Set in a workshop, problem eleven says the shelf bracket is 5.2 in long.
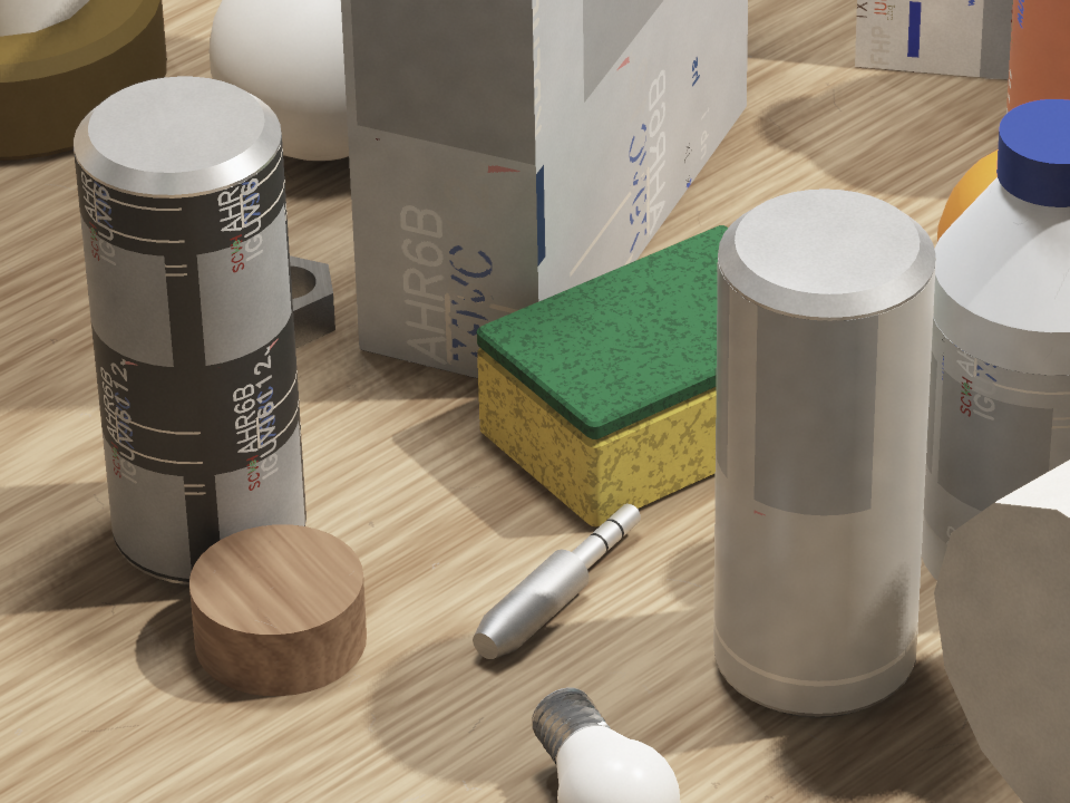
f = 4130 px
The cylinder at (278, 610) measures 1.8 in across.
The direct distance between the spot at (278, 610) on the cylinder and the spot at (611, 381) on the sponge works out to 4.6 in.
